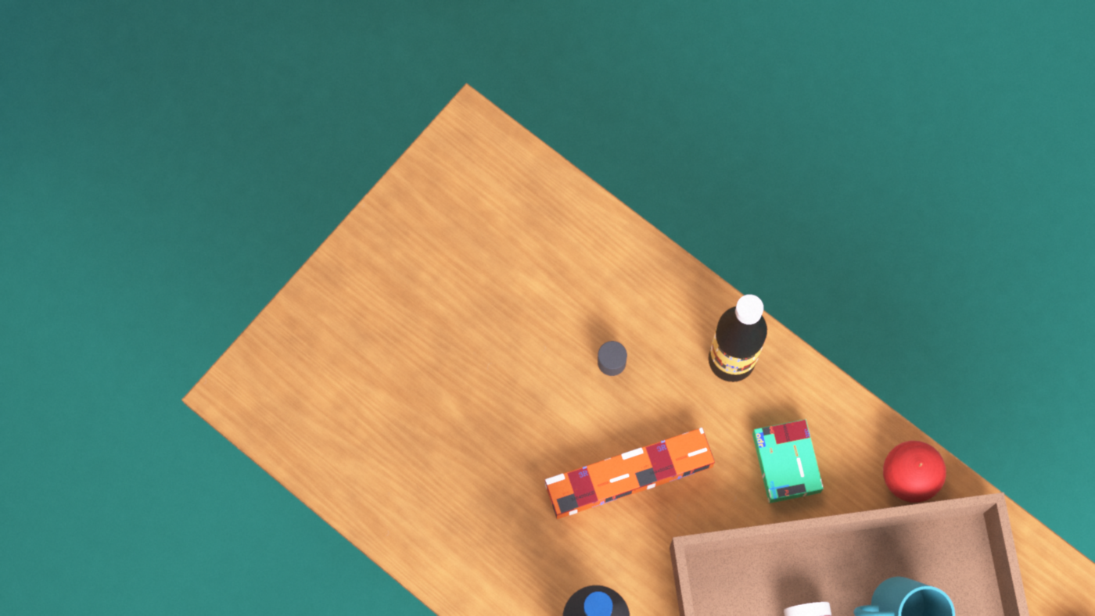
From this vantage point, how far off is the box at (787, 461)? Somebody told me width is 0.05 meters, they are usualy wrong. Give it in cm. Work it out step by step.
Physical size ≈ 6.8 cm
Endpoints: (760, 467), (814, 454)
Size in the image = √((814 - 760)² + (467 - 454)²) = 56 px
Focal length ≈ 1850 px
Depth = focal length · physical size / size in the image = 1850 · 6.8 / 56 = 224.6 cm
